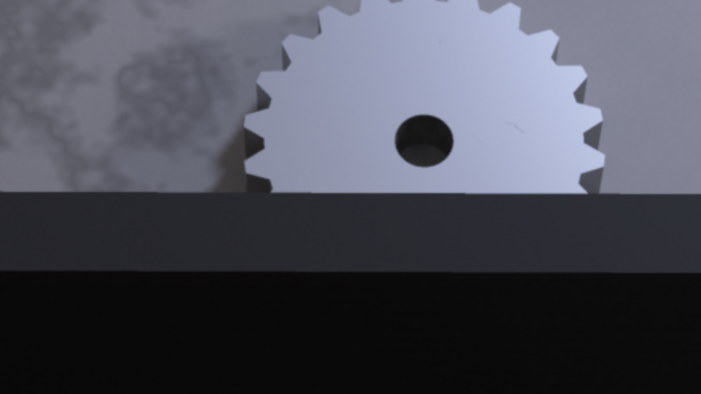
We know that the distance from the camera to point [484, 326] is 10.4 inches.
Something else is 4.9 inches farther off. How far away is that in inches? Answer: 15.3 inches
